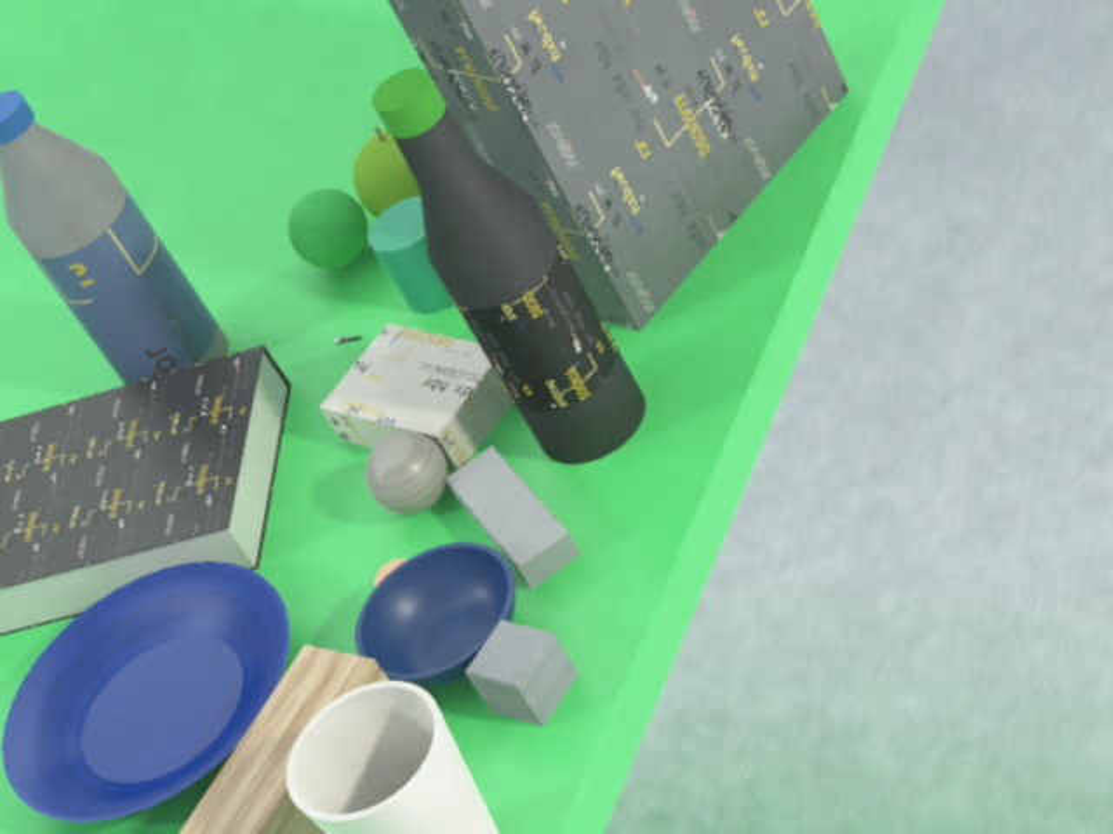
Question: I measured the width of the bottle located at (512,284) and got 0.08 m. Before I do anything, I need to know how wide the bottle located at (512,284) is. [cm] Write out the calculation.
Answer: Real size ≈ 8.0 cm (given)
Answer: 8.0 cm
